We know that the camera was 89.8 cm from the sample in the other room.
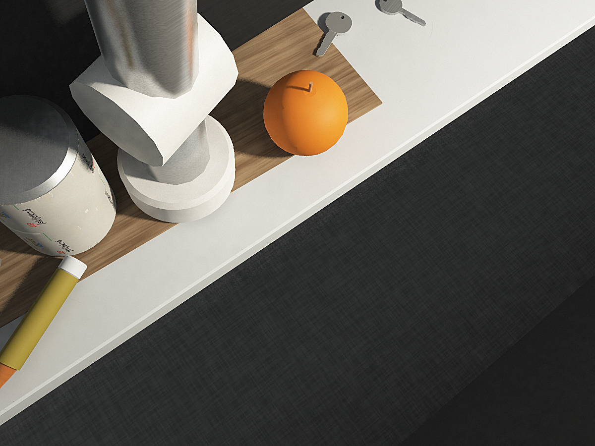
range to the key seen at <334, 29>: 50.2 cm
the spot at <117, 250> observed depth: 41.3 cm
